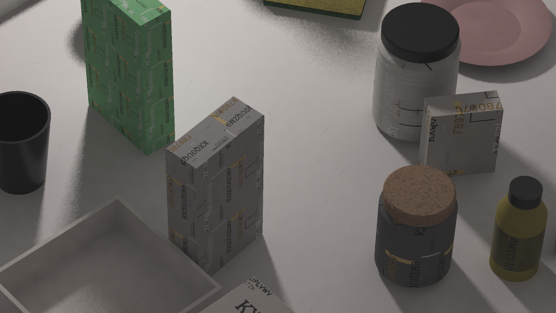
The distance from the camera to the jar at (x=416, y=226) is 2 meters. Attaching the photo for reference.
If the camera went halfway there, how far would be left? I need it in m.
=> 1 meter
